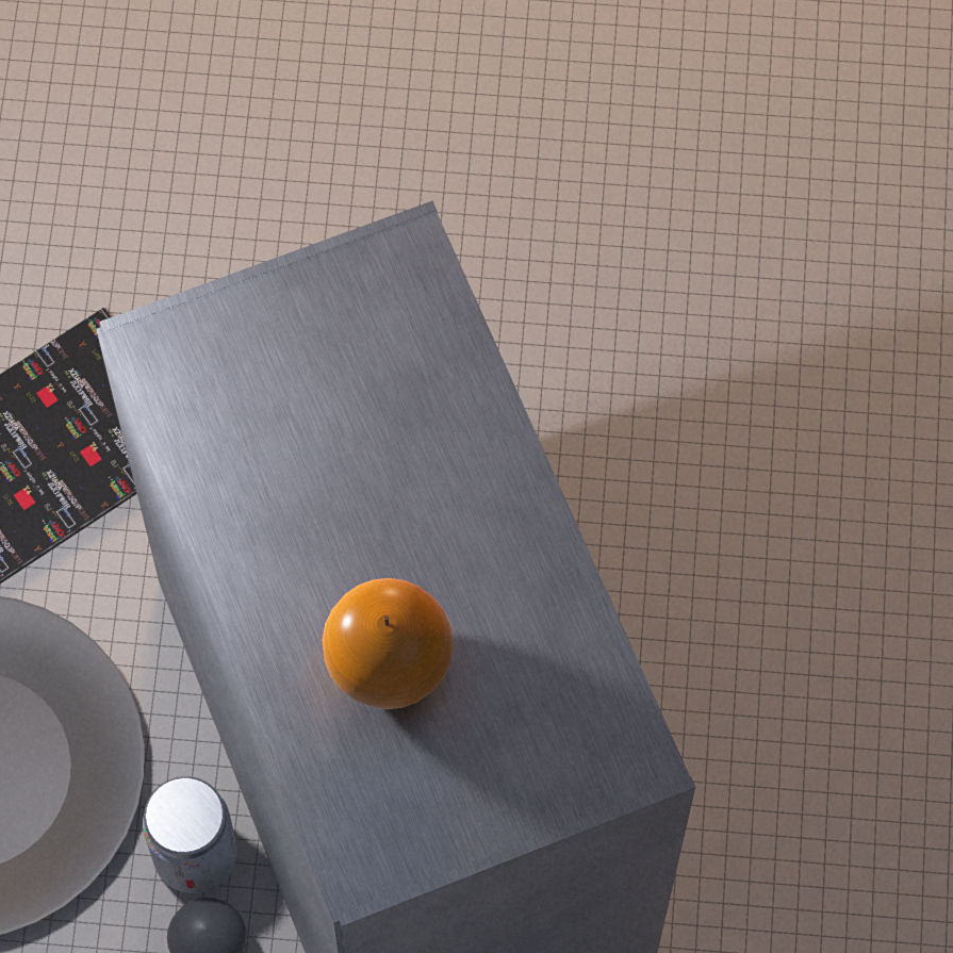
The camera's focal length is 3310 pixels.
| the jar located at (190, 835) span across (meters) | 0.06 |
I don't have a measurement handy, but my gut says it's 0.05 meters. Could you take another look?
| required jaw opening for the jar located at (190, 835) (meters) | 0.06 |
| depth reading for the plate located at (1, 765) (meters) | 2.42 |
